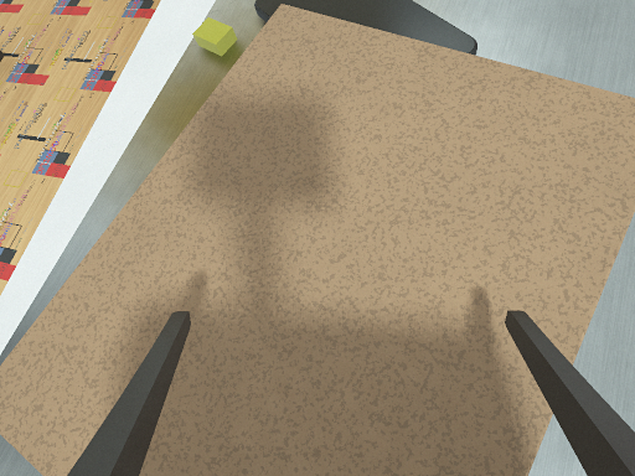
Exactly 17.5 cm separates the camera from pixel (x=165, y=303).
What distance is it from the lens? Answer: 17.5 cm
